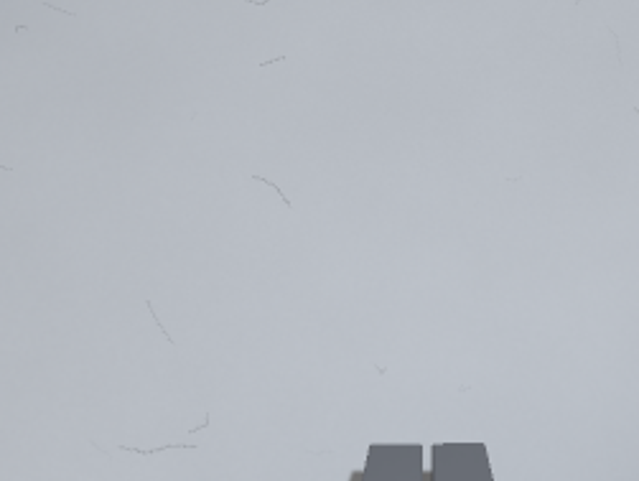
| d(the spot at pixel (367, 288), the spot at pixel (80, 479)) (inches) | 2 |
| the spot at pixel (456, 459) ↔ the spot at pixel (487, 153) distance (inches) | 2 |
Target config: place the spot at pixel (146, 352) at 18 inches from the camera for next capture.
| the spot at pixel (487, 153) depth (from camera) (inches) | 5 |
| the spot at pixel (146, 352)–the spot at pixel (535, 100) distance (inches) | 3 |
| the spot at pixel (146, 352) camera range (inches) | 5 |
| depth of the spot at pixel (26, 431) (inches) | 5 |
